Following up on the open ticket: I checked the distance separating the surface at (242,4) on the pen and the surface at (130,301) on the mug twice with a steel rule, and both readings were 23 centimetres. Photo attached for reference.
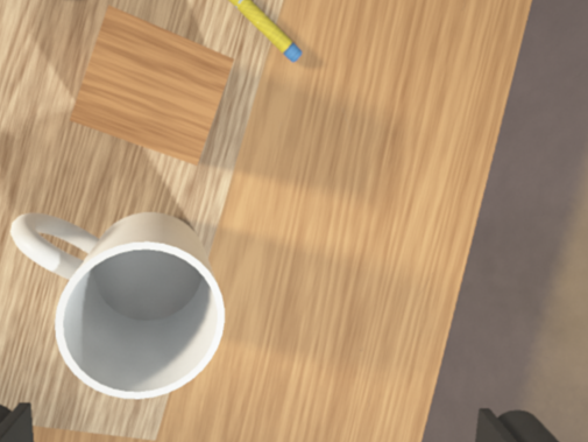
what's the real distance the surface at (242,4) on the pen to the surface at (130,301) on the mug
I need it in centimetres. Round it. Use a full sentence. The straight-line distance between the surface at (242,4) on the pen and the surface at (130,301) on the mug is 23 centimetres.
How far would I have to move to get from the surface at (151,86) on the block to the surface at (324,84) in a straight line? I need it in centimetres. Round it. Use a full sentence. As the crow flies, the surface at (151,86) on the block to the surface at (324,84) is 15 centimetres.
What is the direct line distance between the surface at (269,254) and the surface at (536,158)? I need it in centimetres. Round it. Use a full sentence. As the crow flies, the surface at (269,254) to the surface at (536,158) is 47 centimetres.
